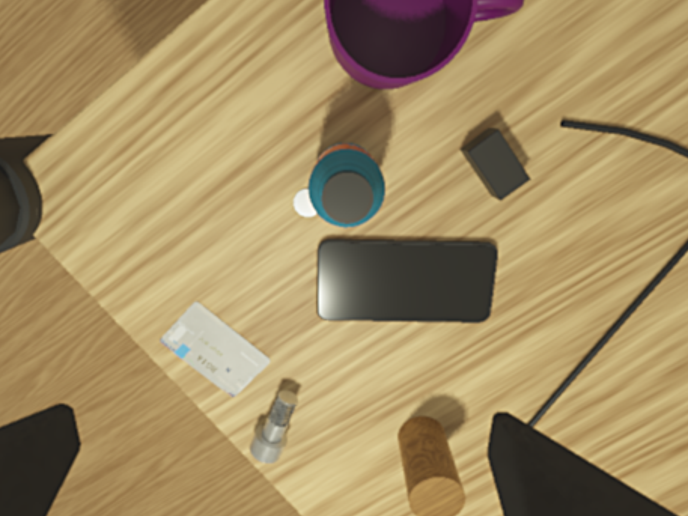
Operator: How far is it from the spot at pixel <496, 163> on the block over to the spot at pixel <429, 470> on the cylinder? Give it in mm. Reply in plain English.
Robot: Straight-line distance, the spot at pixel <496, 163> on the block to the spot at pixel <429, 470> on the cylinder: 246 millimeters.
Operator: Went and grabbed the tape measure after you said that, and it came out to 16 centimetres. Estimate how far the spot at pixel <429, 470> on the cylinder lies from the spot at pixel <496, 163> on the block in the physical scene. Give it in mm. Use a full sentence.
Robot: A string stretched from the spot at pixel <496, 163> on the block to the spot at pixel <429, 470> on the cylinder would measure 160 millimeters.
